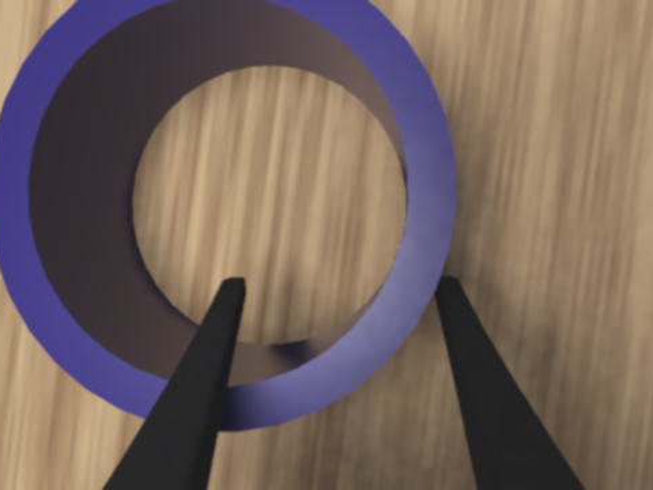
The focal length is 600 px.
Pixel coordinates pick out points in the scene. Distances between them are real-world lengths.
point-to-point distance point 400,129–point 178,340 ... 7.5 cm.
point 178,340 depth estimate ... 14.7 cm.
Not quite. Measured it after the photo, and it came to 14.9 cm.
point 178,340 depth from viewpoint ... 14.9 cm.
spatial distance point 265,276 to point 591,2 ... 11.2 cm.
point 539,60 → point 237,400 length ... 11.5 cm.
